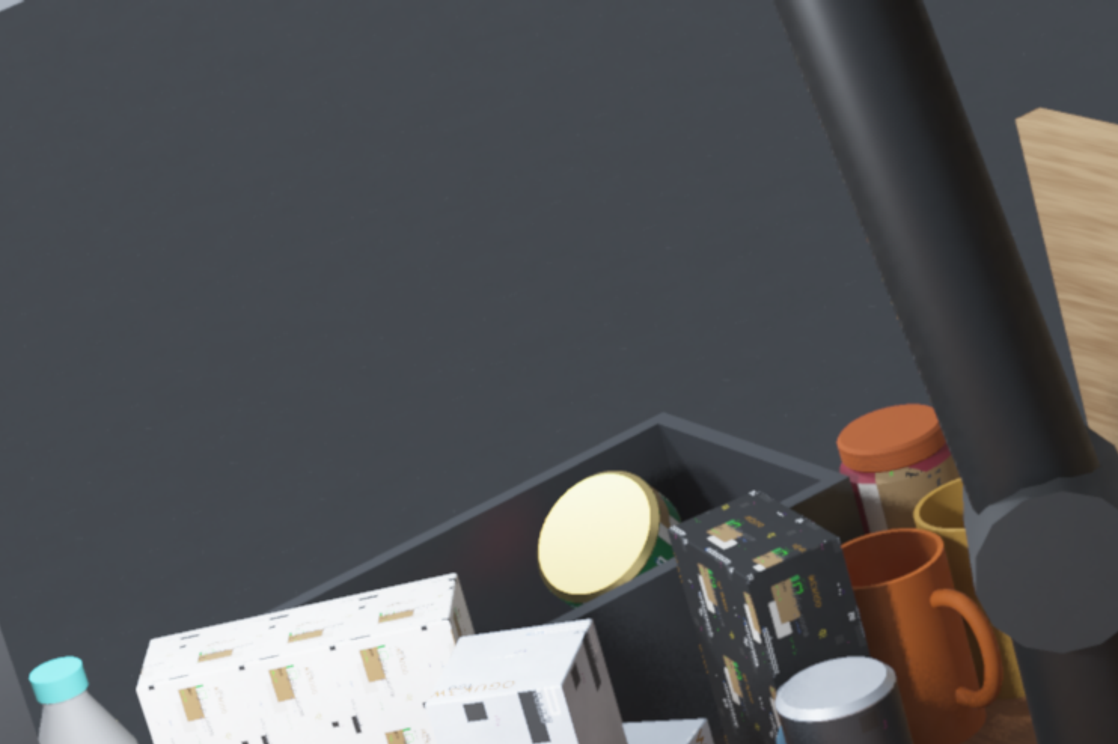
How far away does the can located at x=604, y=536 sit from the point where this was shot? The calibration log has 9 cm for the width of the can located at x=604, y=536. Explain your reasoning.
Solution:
True size: about 9.0 cm (your figure)
Edge pixels: (538, 565), (667, 499)
Apparent size = sqrt((667 - 538)^2 + (565 - 499)^2) = 145 px
Focal length: about 5000 px
Distance = focal length * true size / apparent size = 5000 * 9.0 / 145 = 310.3 cm
